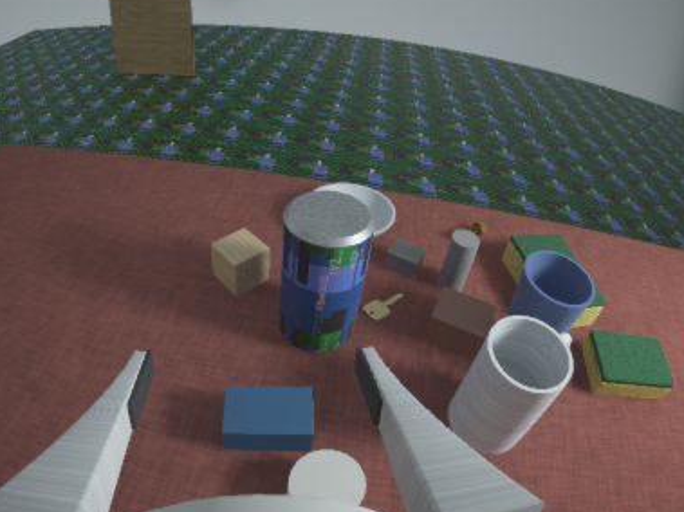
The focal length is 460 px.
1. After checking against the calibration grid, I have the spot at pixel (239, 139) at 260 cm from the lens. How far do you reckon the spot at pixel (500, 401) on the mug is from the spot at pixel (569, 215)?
~240 cm
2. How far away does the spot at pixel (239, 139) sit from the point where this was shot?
260 cm
